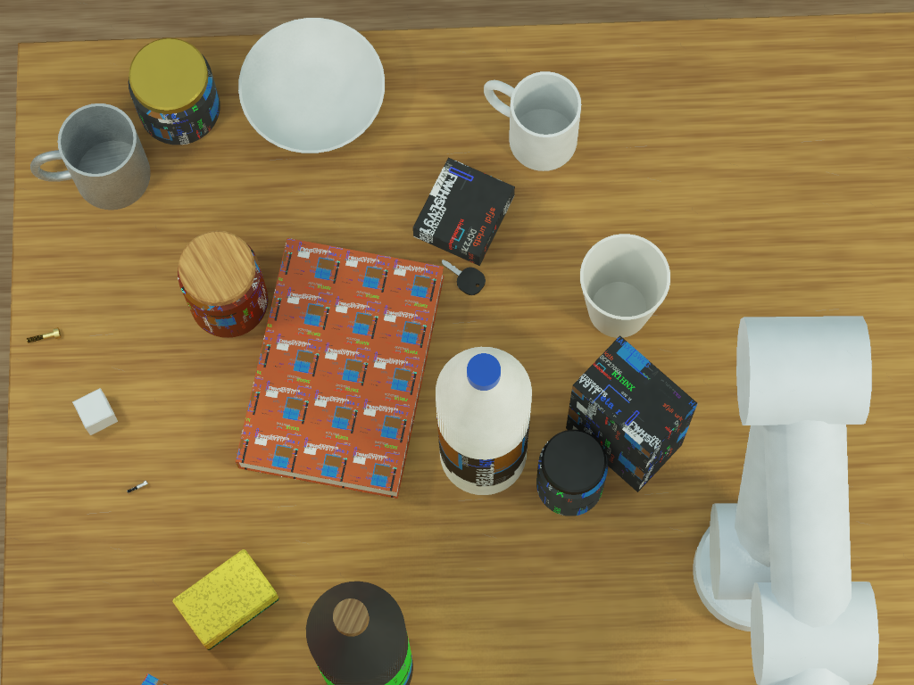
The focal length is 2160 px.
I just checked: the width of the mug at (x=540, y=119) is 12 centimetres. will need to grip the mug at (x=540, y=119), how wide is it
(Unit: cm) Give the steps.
Actual size = 12.0 cm (given)
So the width is 12.0 cm.
